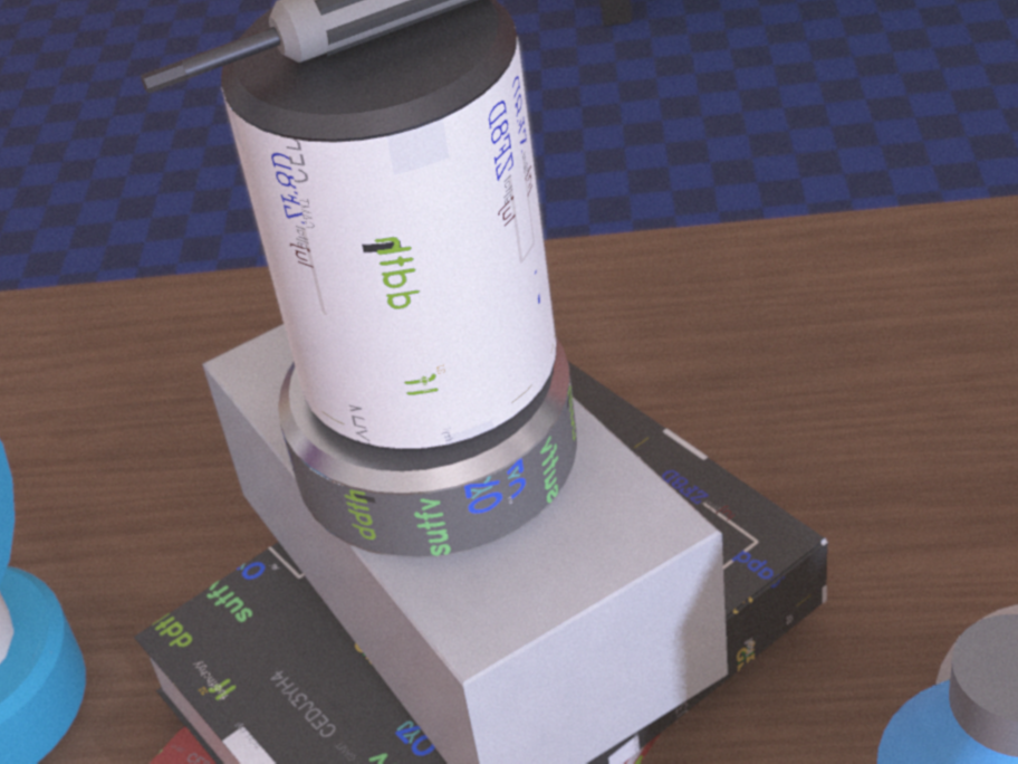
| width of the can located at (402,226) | 0.071 metres |
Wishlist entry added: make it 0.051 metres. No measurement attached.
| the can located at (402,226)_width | 0.071 metres |
